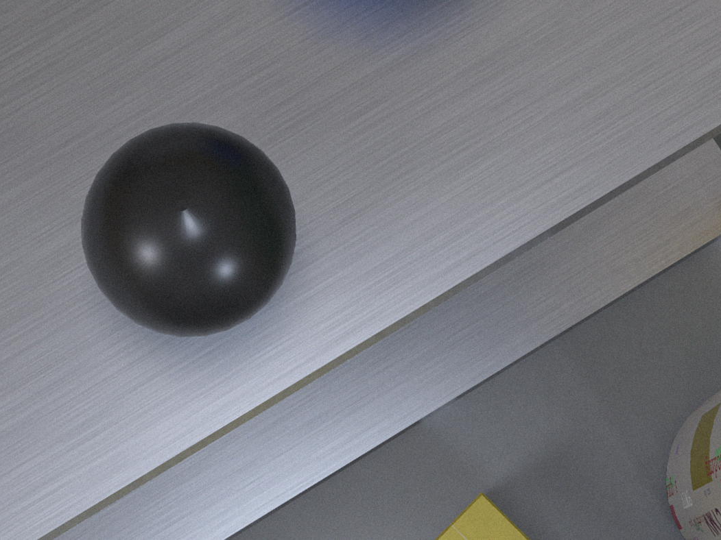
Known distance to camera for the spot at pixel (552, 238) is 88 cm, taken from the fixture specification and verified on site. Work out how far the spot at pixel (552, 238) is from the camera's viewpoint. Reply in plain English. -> 88 cm, as you mentioned.
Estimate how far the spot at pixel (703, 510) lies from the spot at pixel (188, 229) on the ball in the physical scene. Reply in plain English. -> 36.2 cm
